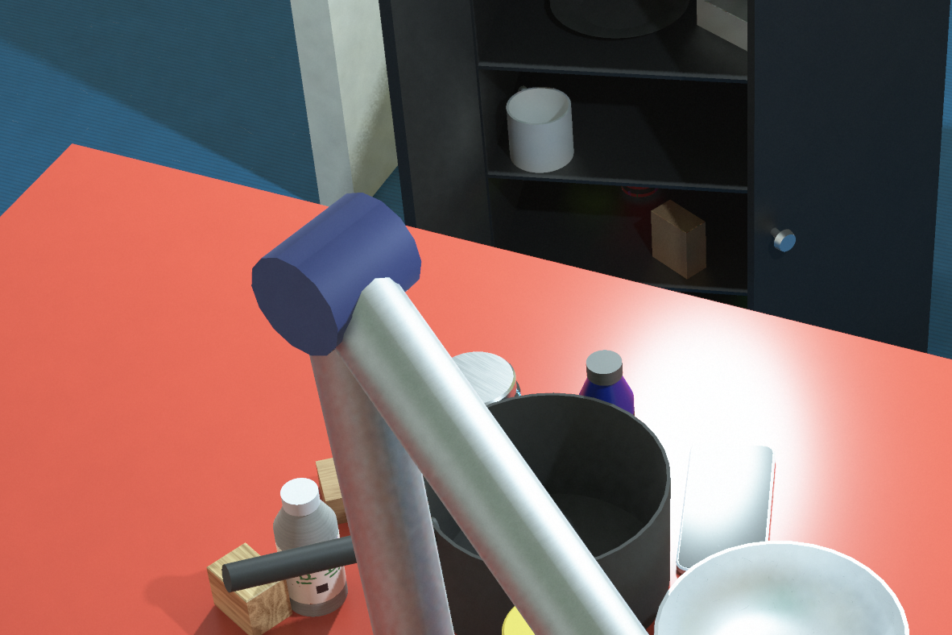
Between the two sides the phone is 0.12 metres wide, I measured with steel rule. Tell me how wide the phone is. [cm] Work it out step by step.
Real size ~ 12.0 cm, as given
So the width is 12.0 cm.
